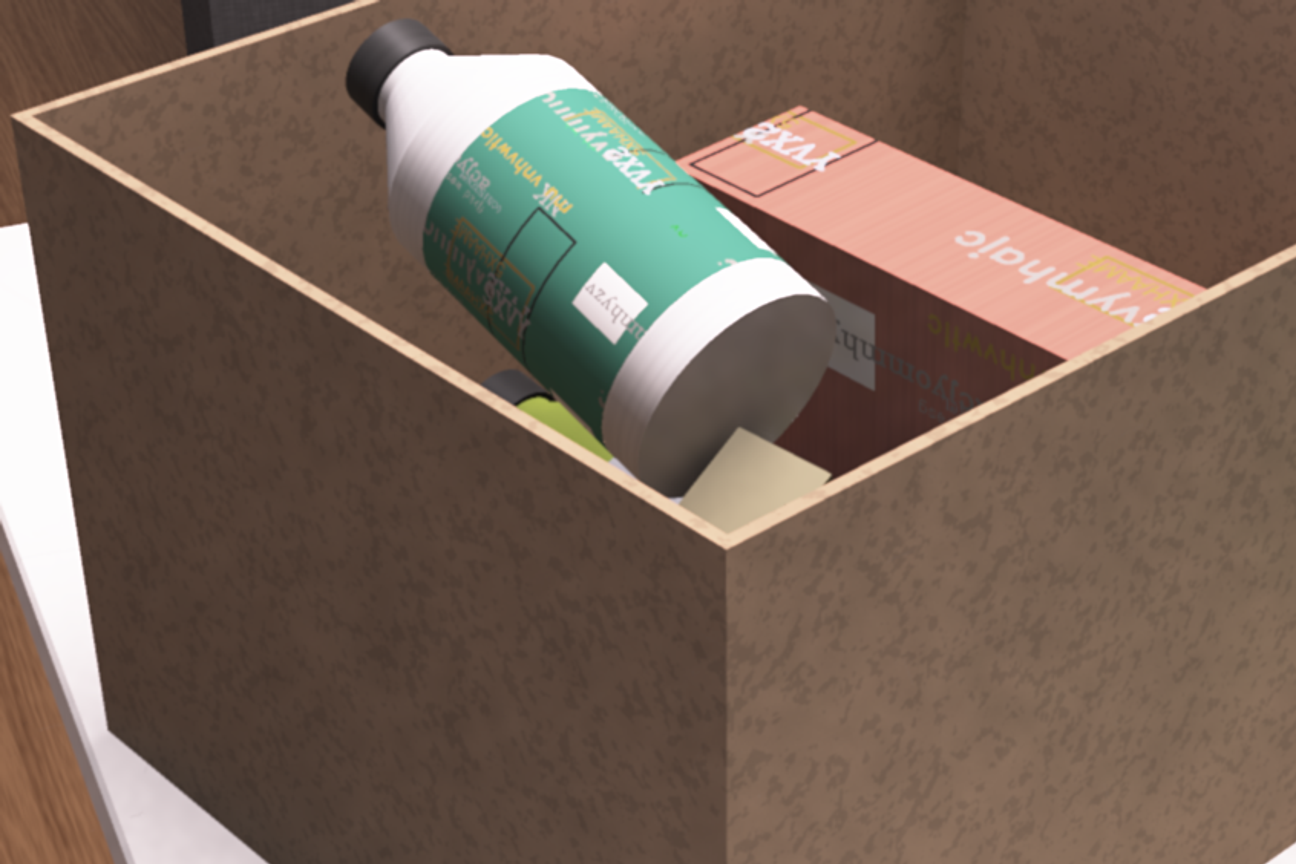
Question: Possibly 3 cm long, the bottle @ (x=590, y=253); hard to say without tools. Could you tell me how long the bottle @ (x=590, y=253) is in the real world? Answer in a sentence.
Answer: The true length of the bottle @ (x=590, y=253), not its pixel size, is 16.4 cm.

